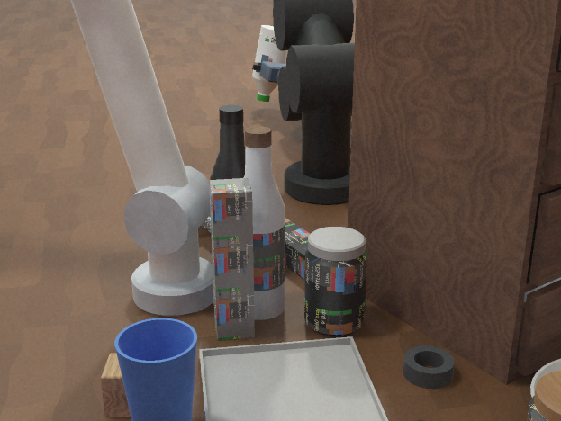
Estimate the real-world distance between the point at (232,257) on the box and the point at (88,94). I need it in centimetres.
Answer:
119.1cm
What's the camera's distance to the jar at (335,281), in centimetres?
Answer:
88.1cm
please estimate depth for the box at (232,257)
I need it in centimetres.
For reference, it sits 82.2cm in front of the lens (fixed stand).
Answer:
82.2cm
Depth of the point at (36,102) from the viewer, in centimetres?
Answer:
176.3cm
